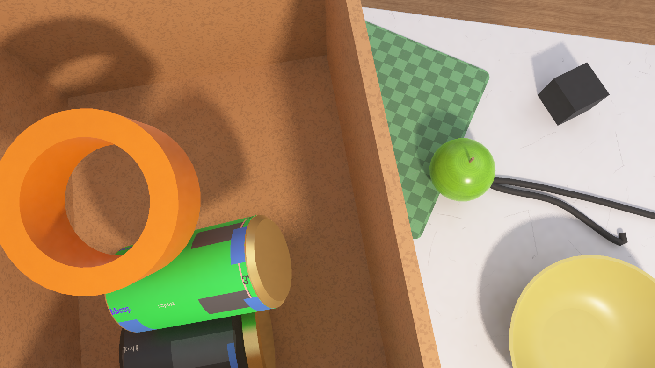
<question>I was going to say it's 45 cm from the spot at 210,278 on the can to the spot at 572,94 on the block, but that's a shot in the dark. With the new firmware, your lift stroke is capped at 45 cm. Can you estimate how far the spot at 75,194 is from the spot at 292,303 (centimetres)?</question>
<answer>It comes to 24.8 centimetres.</answer>
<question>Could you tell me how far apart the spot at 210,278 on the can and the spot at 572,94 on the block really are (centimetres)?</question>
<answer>I'd say 38.8 centimetres.</answer>
